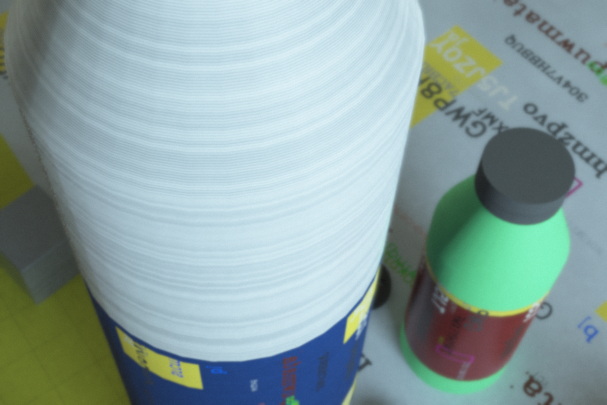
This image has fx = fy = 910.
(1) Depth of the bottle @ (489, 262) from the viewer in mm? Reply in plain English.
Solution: The scene depth at the bottle @ (489, 262) is 307 mm.
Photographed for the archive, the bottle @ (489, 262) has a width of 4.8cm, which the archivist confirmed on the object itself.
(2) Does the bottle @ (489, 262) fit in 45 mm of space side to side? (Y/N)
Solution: N.
